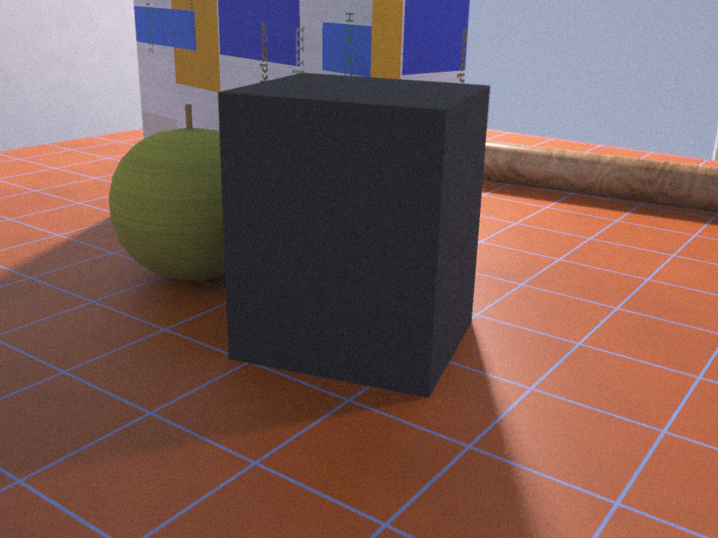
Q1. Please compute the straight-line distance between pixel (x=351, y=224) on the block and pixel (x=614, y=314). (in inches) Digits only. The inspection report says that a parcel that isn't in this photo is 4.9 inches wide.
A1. 5.1

